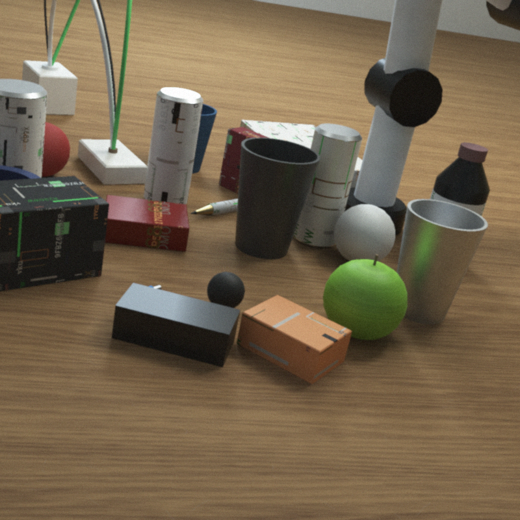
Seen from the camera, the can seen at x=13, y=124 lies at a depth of 82.8 cm.
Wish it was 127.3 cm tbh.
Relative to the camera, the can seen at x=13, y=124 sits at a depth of 82.8 cm.
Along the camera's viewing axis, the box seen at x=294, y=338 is 63.3 cm out.
